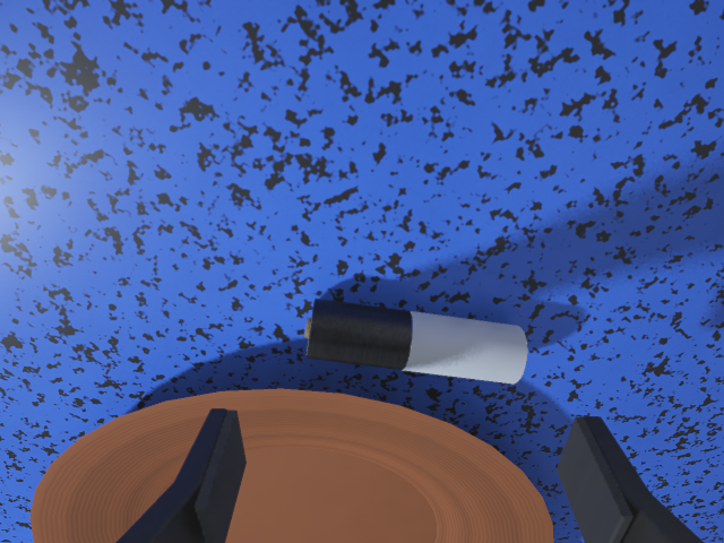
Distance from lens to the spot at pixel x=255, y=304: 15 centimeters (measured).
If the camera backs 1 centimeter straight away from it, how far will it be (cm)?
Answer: 16 centimeters
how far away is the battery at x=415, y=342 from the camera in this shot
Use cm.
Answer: roughly 14 centimeters
